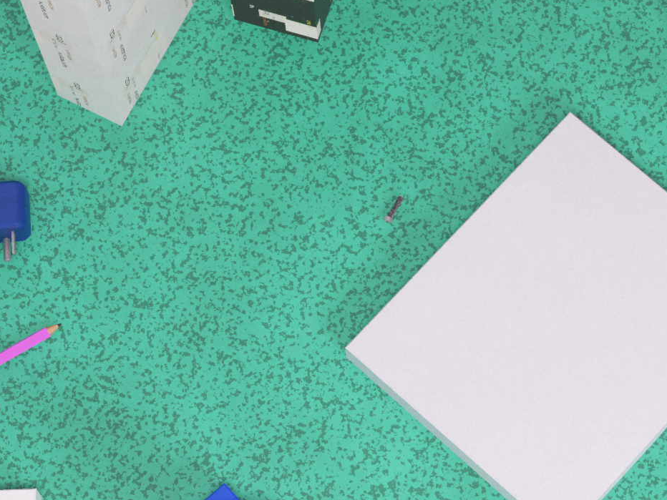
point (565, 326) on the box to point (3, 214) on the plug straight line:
0.37 metres
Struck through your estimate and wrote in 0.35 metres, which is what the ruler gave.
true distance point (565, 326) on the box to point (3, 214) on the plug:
0.35 metres
